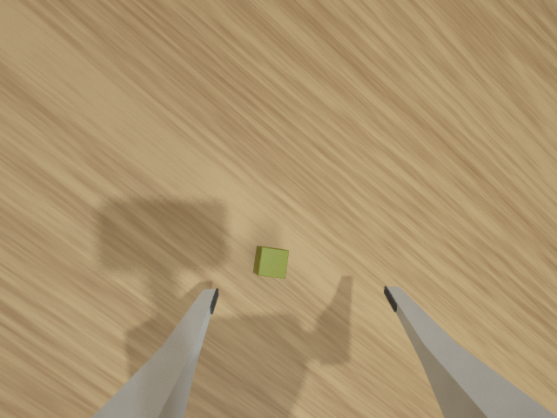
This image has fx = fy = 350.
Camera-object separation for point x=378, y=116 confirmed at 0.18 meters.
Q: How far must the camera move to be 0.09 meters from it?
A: 0.09 meters
